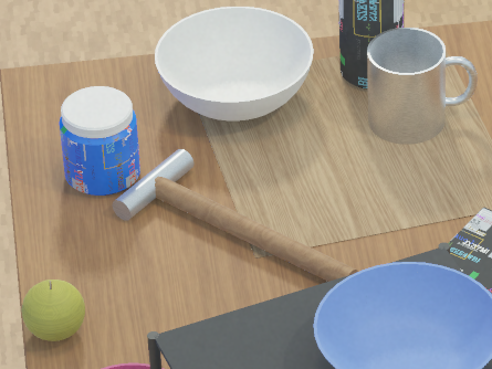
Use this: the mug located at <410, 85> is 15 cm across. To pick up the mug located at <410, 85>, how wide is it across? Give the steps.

Actual size ≈ 15.0 cm (given)
There's nothing to calculate: the width is 15.0 cm.
